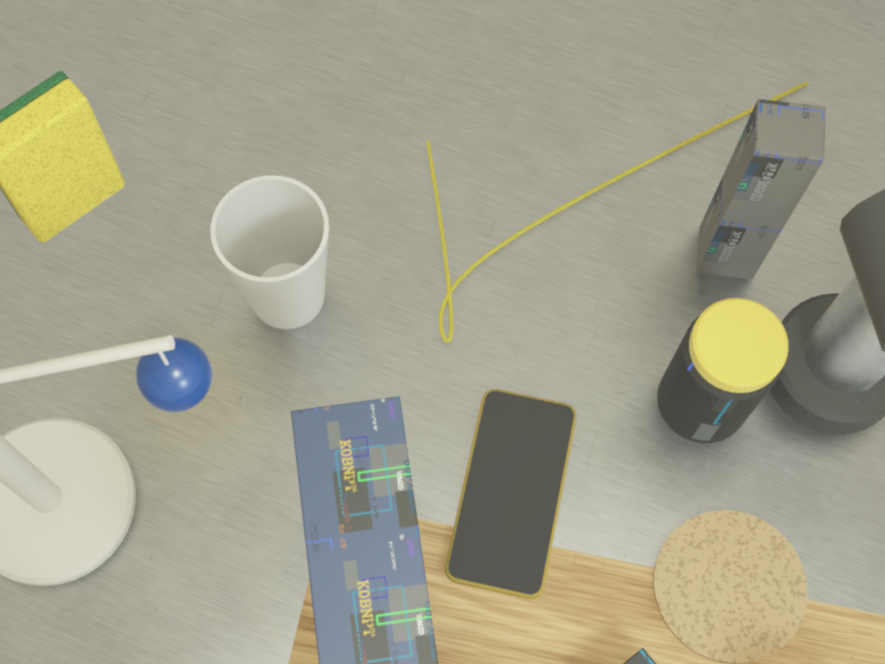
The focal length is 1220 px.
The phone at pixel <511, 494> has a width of 0.068m.
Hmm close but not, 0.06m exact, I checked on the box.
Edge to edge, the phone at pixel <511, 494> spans 0.06m.
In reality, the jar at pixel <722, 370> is 0.055m wide.
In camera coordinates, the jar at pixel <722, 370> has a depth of 0.672m.
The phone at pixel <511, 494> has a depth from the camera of 0.749m.
